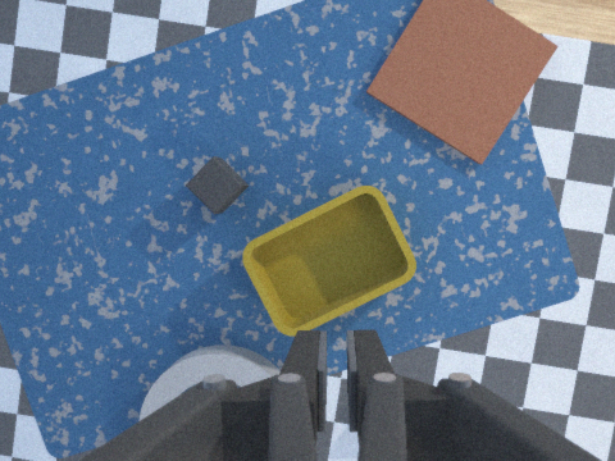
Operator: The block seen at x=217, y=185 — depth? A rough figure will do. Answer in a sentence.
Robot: The depth is 41 centimeters.
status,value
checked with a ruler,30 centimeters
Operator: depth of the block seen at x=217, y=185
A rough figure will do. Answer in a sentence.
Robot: I'll go with the given 30 centimeters.
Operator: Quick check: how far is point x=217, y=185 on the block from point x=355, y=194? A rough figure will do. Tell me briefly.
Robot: 7 centimeters
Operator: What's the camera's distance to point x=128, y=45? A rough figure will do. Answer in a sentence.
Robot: That's 32 centimeters.
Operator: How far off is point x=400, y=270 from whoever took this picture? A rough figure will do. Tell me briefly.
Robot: 31 centimeters.
